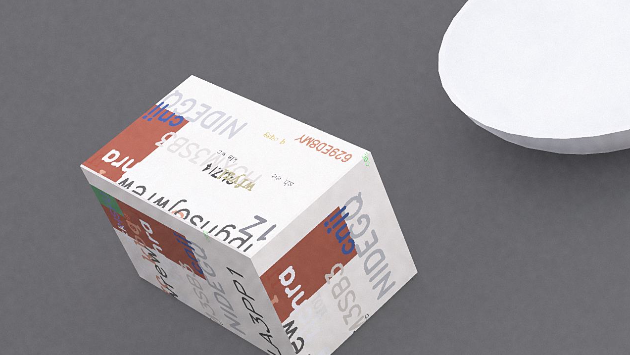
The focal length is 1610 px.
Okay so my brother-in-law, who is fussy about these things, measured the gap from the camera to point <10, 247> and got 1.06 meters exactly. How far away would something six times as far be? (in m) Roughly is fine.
6.36 meters
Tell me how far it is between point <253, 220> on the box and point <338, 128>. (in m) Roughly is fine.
0.21 meters
